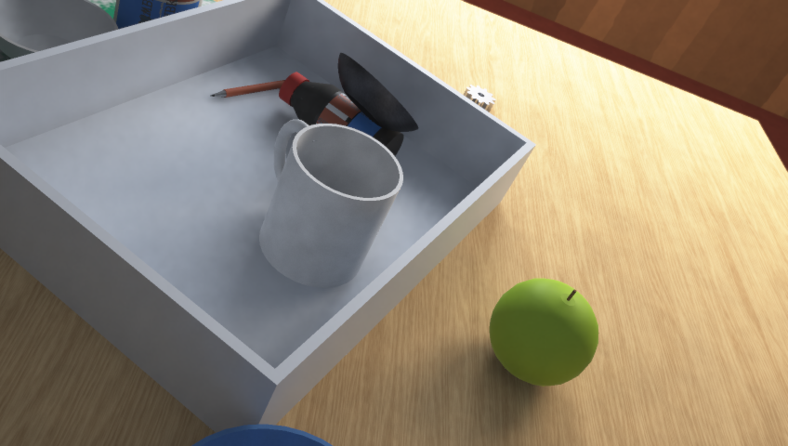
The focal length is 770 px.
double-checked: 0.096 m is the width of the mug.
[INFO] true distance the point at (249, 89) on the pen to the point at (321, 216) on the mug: 0.292 m
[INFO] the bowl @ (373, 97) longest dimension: 0.095 m
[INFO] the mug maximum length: 0.148 m
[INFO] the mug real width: 0.096 m
